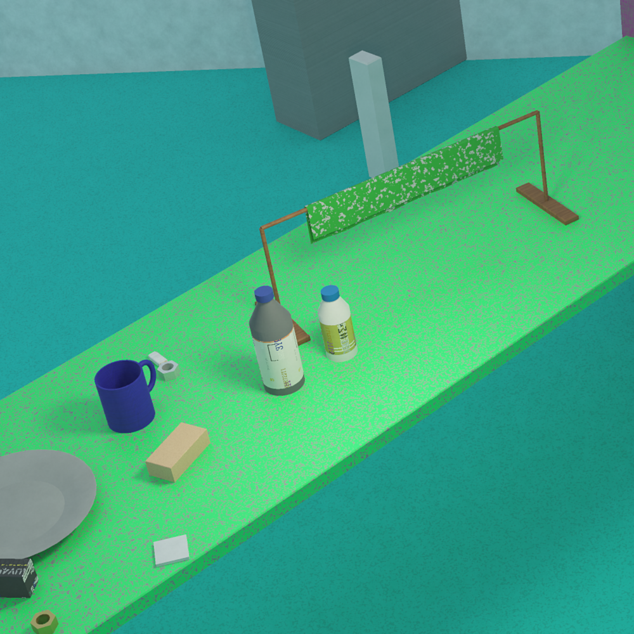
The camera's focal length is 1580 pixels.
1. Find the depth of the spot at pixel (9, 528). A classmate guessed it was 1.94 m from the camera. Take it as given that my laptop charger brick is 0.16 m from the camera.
2.43 m.
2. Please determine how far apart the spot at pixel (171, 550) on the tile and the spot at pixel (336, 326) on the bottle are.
0.49 m.
